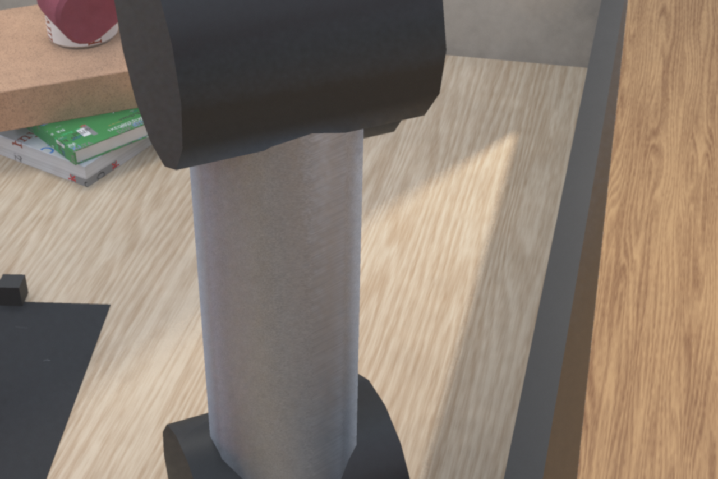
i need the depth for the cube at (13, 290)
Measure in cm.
Roughly 104.1 cm from the viewpoint.
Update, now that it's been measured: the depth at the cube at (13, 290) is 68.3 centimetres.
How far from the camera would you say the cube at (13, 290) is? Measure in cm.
No need to estimate: it's 68.3 cm.
